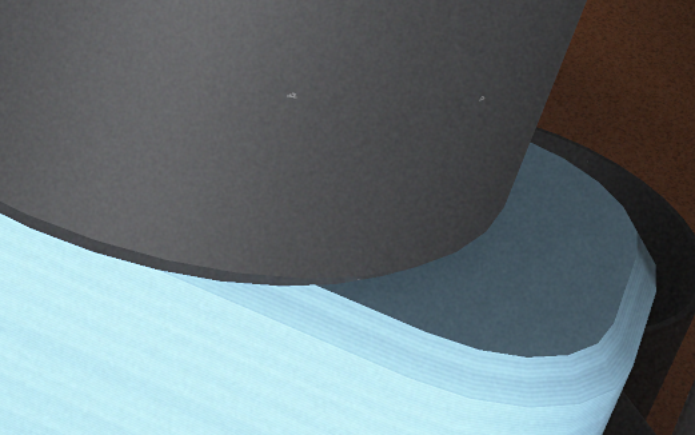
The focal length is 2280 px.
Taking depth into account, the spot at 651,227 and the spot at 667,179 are 22.8 cm apart.
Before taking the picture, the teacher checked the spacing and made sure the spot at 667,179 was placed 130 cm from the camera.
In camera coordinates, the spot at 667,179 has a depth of 130 cm.
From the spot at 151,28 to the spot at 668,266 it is 87.9 cm.
